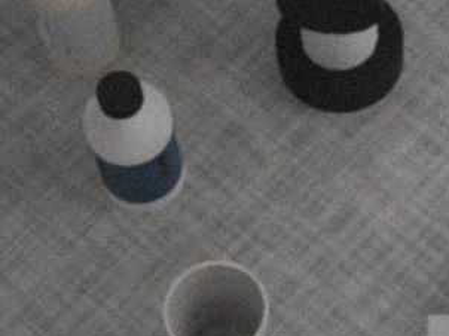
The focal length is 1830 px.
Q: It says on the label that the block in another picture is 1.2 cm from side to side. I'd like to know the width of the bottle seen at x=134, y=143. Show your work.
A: Distance from the camera ≈ 123.1 cm
Endpoints: (94, 154), (173, 127)
Size in pixels = √((173 − 94)² + (154 − 127)²) = 83 px
Physical size = distance from the camera × size in pixels / focal length = 123.1 × 83 / 1830 = 5.6 cm
